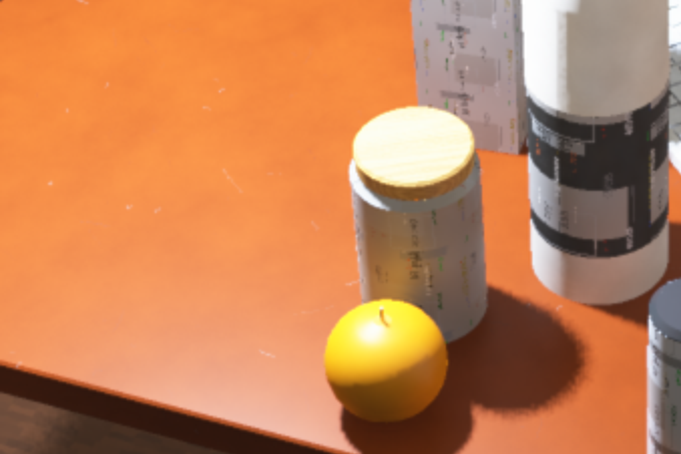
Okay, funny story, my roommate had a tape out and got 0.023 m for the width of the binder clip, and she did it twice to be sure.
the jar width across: 0.08 m.
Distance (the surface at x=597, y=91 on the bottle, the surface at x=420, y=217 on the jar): 0.13 m.
